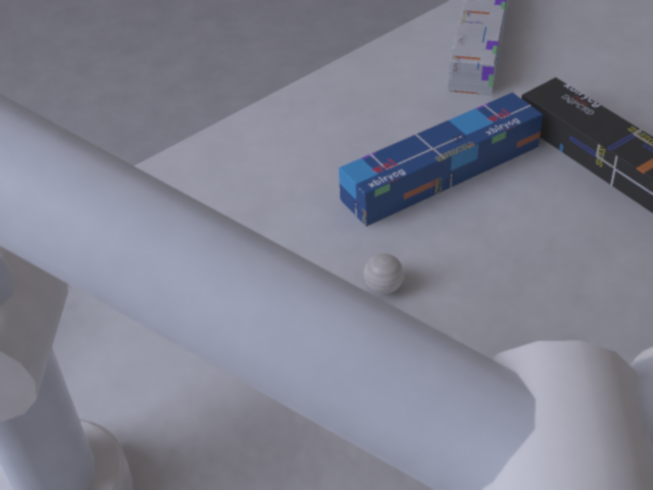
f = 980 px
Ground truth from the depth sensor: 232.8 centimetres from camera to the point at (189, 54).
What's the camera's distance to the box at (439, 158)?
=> 87.4 centimetres
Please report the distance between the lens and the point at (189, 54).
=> 232.8 centimetres
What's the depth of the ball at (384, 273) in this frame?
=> 79.2 centimetres
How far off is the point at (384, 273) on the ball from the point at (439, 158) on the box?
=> 14 centimetres
